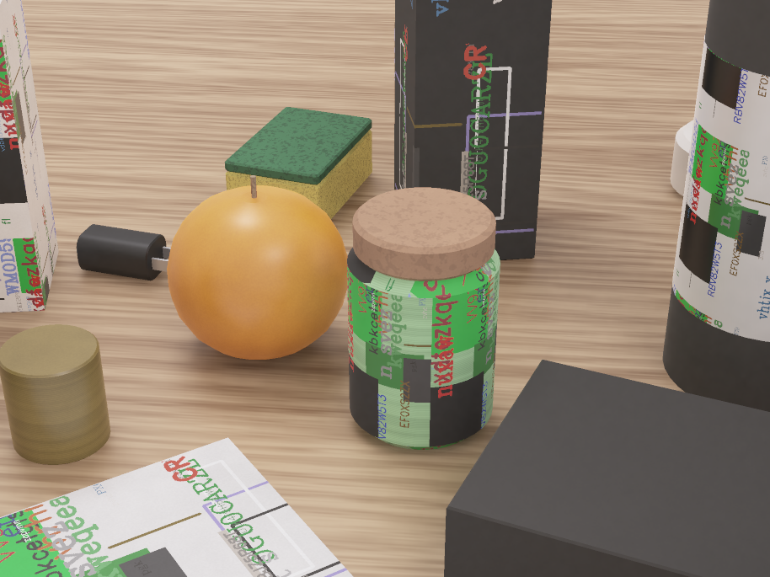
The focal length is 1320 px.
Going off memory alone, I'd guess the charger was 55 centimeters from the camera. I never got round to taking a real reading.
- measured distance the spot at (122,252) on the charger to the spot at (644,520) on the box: 33 centimeters
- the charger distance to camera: 67 centimeters
